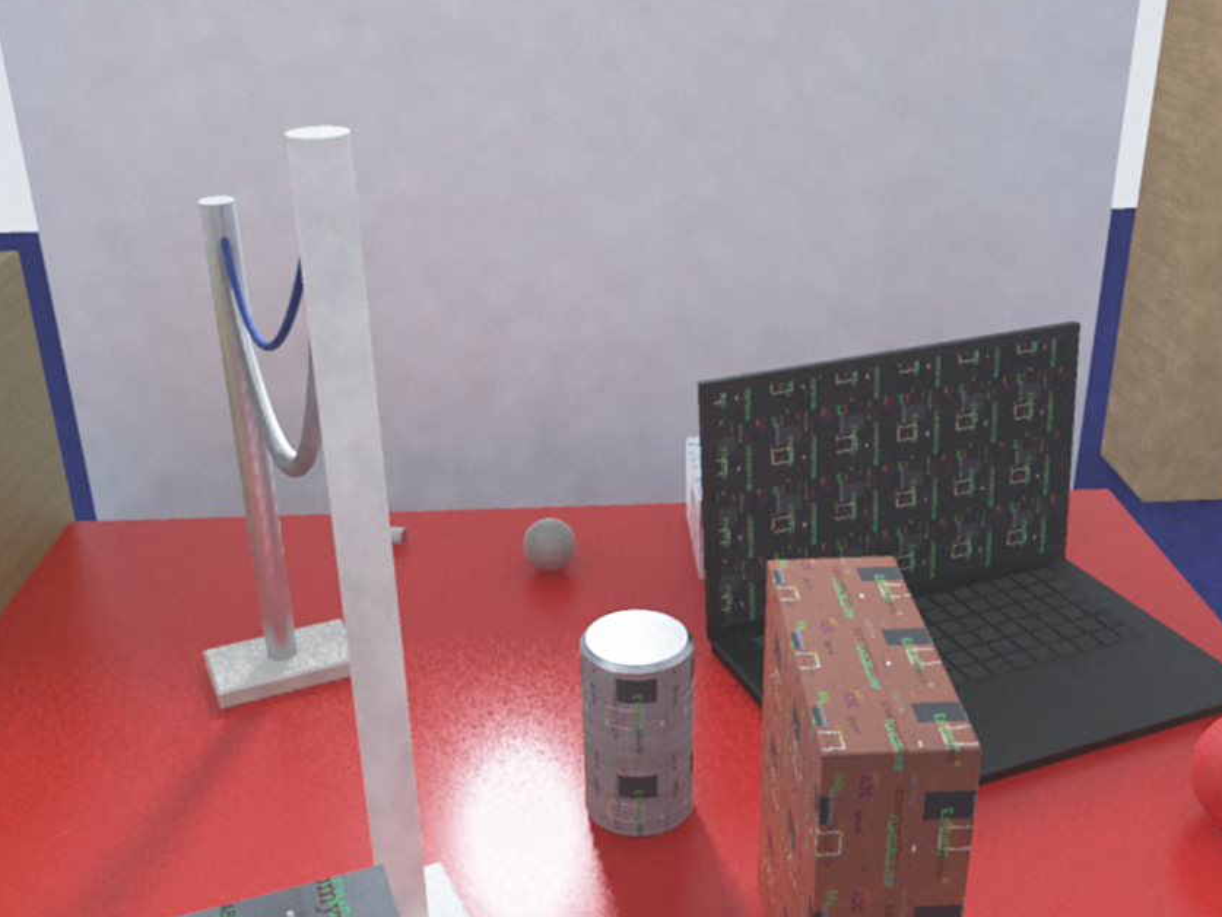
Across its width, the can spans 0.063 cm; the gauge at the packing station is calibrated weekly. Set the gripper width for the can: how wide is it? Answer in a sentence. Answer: I think there's been a mix-up: it looks like 0.063 m, not 0.063 cm.
